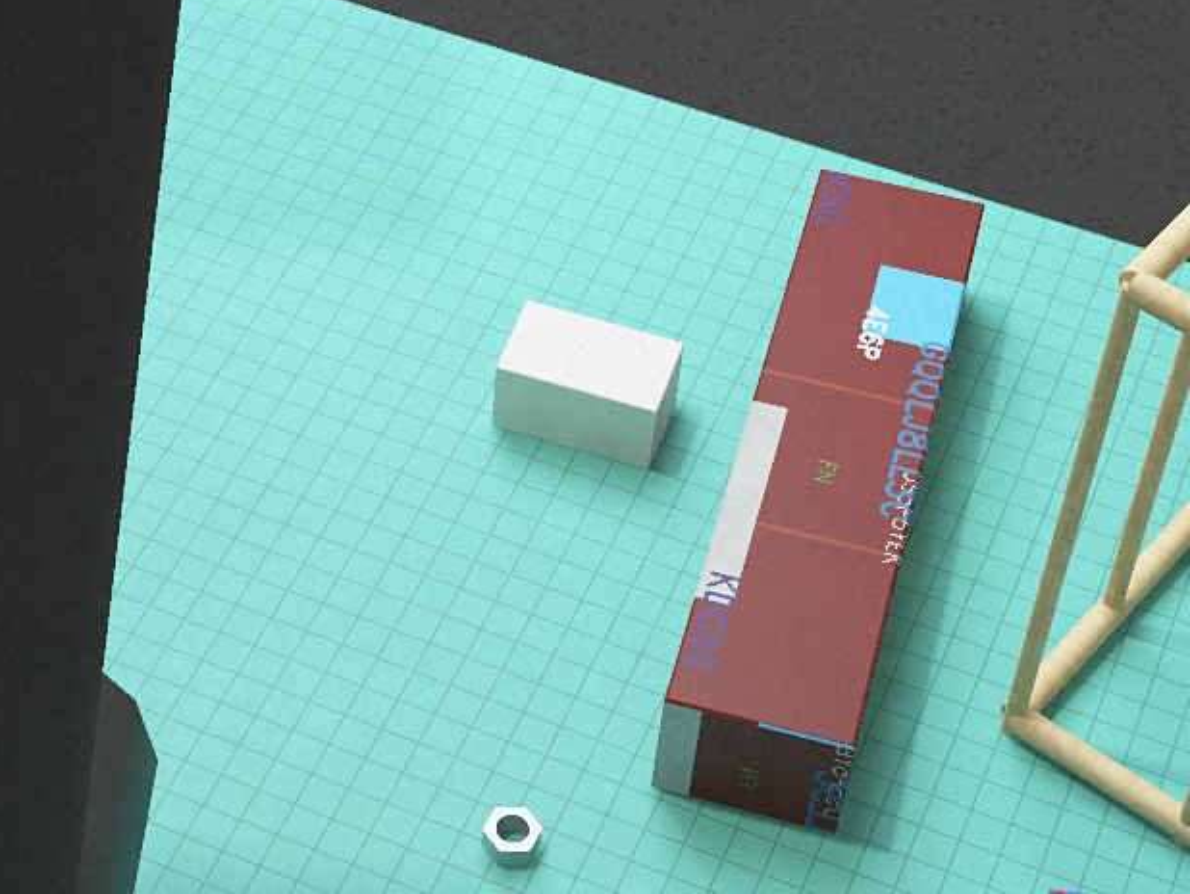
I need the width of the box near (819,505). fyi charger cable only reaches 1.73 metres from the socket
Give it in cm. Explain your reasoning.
Distance ≈ 83.5 cm
Opposite edges: (730, 475), (909, 518)
Apparent size = √((909 - 730)² + (518 - 475)²) = 184 px
Focal length ≈ 3230 px
True size = distance × apparent size / focal length = 83.5 × 184 / 3230 = 4.8 cm
